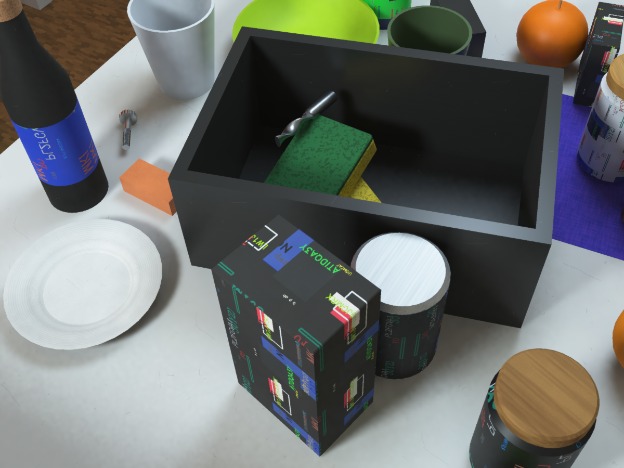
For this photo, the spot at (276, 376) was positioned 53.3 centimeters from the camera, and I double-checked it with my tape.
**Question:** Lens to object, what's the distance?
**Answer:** 53.3 centimeters.

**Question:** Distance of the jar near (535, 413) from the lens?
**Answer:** Roughly 47.3 centimeters.

